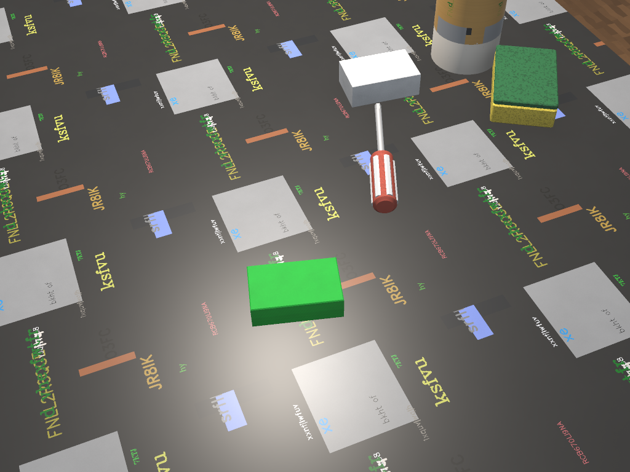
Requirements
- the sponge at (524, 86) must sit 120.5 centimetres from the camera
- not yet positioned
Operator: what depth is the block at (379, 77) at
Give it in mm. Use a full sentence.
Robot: Seen from the camera, the block at (379, 77) lies at a depth of 864 mm.
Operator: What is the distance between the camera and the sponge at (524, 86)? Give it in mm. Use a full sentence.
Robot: Seen from the camera, the sponge at (524, 86) lies at a depth of 845 mm.
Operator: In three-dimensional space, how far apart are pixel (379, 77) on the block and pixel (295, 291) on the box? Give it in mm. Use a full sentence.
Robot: Going straight from pixel (379, 77) on the block to pixel (295, 291) on the box covers 302 mm.
